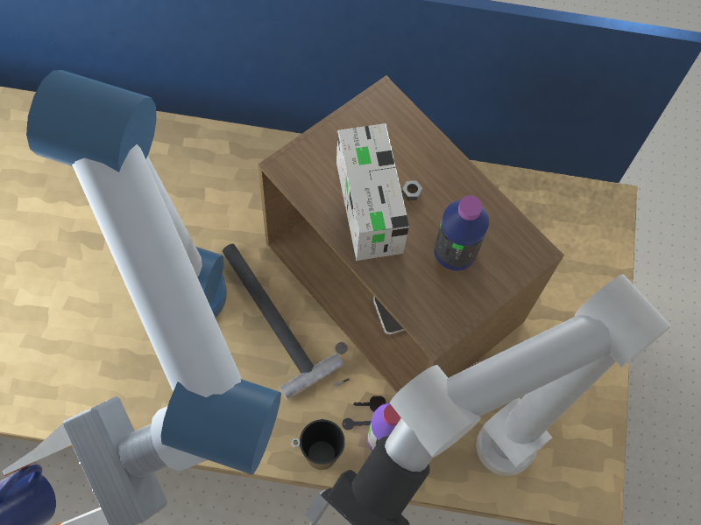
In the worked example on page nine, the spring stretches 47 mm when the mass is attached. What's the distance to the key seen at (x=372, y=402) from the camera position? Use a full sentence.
The key seen at (x=372, y=402) has a depth from the camera of 1588 mm.
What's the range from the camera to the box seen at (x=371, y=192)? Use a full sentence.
The camera sees the box seen at (x=371, y=192) at a depth of 1319 mm.
